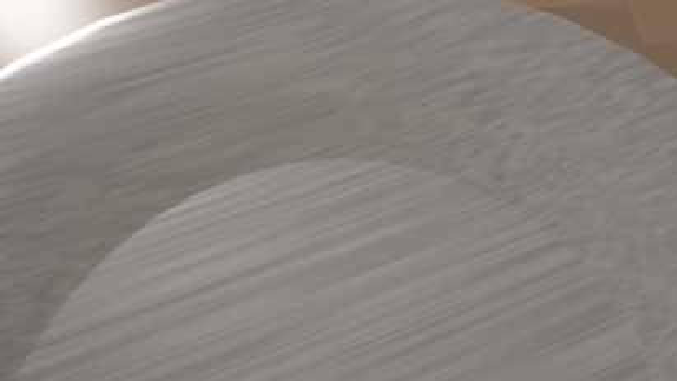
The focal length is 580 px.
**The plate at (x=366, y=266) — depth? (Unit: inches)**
I'd say 5 inches.

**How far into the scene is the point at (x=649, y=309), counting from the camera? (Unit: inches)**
4.6 inches or so.

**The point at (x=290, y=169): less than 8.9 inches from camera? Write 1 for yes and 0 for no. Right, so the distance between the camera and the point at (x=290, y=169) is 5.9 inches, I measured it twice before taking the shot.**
1

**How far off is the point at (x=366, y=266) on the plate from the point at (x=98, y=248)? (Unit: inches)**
Straight line: 2.5 inches.

